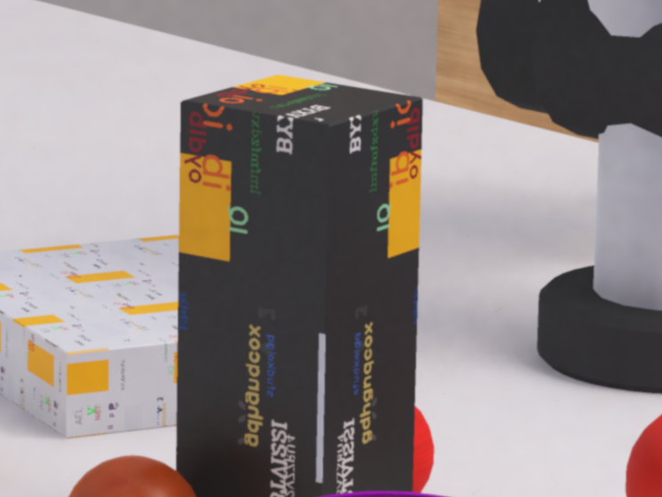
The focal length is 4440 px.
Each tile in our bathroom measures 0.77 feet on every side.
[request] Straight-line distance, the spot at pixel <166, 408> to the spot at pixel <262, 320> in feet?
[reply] 0.8 feet
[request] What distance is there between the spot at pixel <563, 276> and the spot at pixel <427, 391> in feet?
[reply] 0.4 feet
